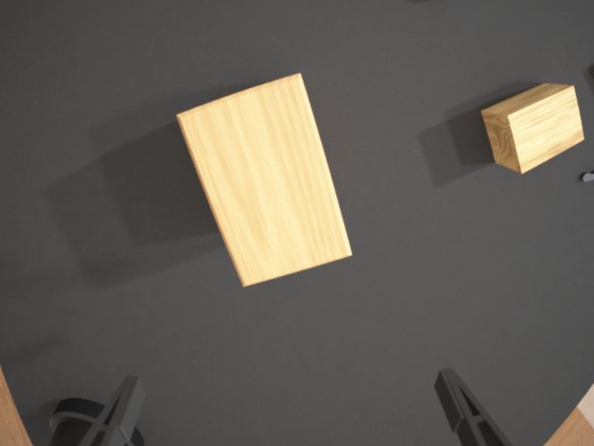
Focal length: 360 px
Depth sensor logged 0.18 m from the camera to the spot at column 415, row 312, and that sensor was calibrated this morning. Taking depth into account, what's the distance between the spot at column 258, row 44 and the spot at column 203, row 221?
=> 0.078 m
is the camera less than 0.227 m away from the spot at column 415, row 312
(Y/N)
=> Y
